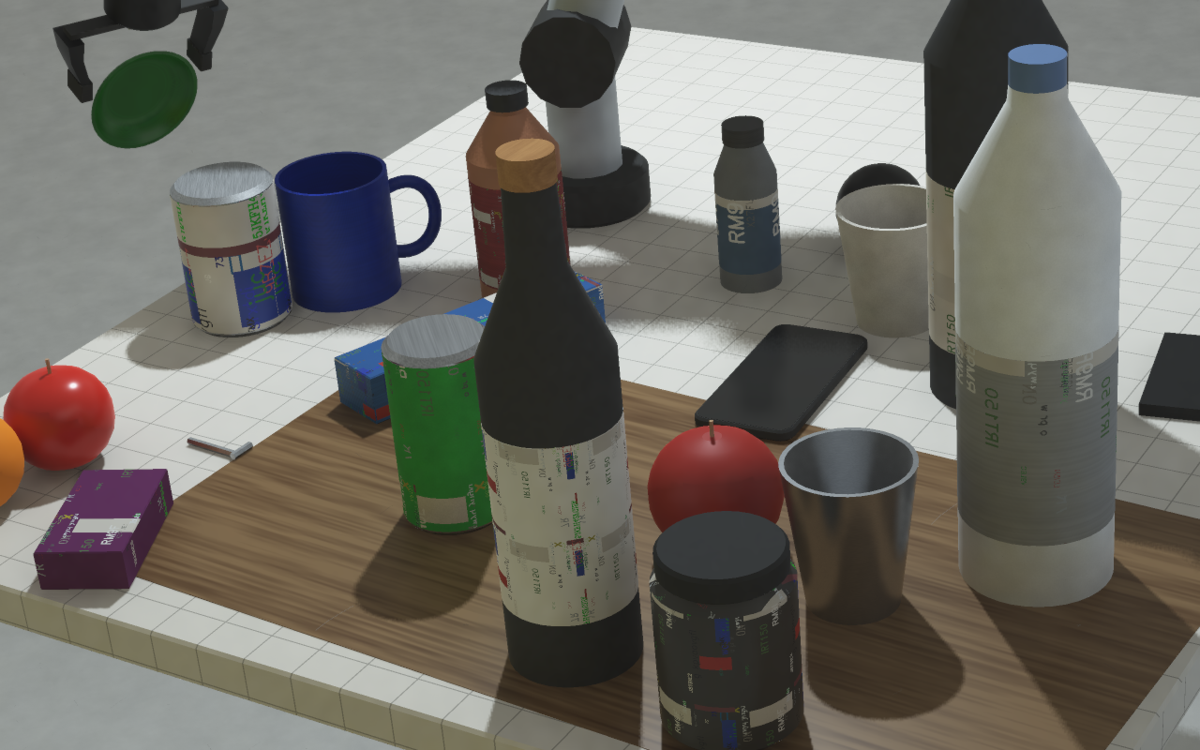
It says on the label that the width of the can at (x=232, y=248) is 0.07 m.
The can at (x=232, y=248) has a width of 0.07 m.
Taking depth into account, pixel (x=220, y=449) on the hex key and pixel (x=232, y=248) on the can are 0.18 m apart.
